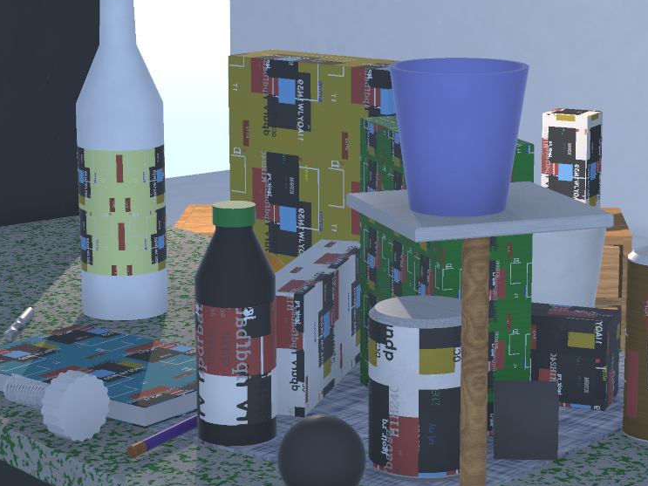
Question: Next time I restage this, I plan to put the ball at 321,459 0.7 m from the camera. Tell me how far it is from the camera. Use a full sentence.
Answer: The range from the camera to the ball at 321,459 is 1.2 m.

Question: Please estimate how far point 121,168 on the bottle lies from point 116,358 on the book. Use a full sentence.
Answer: From point 121,168 on the bottle to point 116,358 on the book it is 0.2 m.

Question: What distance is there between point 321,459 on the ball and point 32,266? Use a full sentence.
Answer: Taking depth into account, point 321,459 on the ball and point 32,266 are 0.8 m apart.

